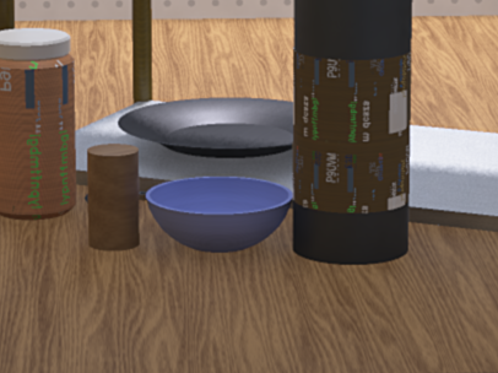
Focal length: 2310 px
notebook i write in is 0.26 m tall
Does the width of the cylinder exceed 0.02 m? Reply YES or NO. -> YES
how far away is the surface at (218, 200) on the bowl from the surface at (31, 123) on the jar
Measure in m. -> 0.16 m
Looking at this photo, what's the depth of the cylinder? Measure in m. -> 1.74 m
